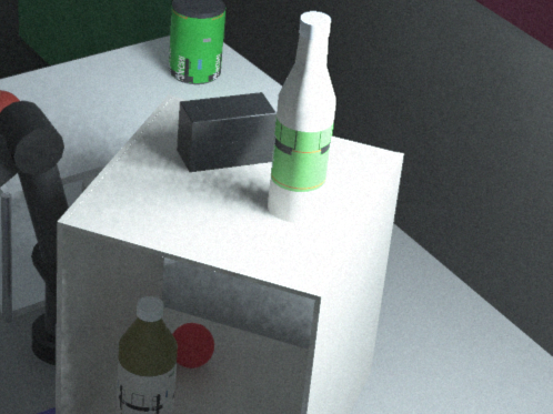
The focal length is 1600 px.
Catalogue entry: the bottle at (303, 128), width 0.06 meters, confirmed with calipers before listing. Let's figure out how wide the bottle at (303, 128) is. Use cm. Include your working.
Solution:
Actual size = 6.0 cm (from the question)
No estimate is needed, so the answer is 6.0 cm.
